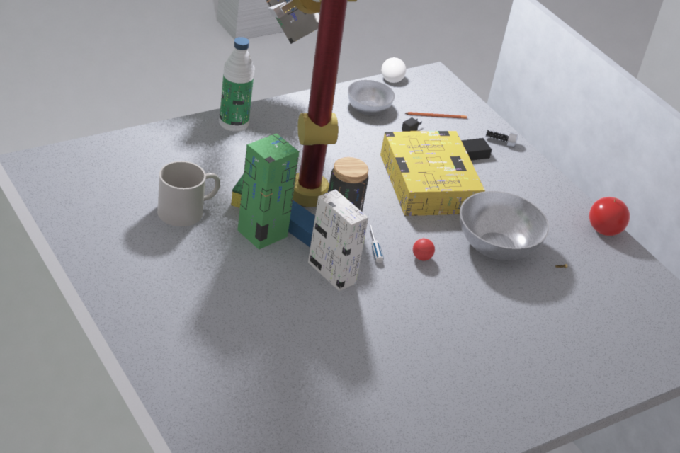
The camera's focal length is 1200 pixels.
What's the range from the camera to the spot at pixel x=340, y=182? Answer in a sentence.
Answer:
It's roughly 223cm from the lens.
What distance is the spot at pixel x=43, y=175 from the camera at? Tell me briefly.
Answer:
Looks like 233cm.
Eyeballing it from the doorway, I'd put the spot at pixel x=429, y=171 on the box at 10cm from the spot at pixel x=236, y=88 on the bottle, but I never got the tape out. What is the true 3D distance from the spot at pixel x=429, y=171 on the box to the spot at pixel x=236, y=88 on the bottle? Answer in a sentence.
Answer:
I get 43cm.
